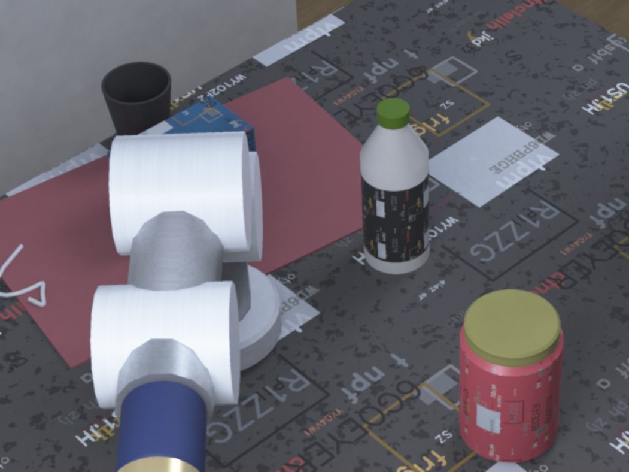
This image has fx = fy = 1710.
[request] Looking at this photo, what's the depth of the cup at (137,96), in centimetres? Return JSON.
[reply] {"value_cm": 180}
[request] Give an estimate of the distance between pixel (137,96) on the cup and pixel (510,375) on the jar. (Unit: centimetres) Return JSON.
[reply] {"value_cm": 60}
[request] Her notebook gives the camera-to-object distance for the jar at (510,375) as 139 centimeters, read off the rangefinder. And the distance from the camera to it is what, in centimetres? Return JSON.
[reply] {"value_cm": 139}
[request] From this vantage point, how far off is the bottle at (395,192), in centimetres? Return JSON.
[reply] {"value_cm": 158}
